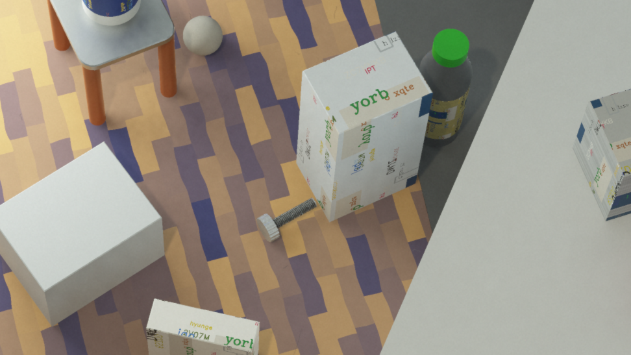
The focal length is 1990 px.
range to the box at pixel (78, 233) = 5 feet
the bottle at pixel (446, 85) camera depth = 6 feet
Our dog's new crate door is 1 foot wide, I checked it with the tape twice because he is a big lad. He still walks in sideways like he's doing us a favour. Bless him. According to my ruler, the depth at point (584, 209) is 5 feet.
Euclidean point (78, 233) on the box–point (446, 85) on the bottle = 1 foot
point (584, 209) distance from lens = 5 feet
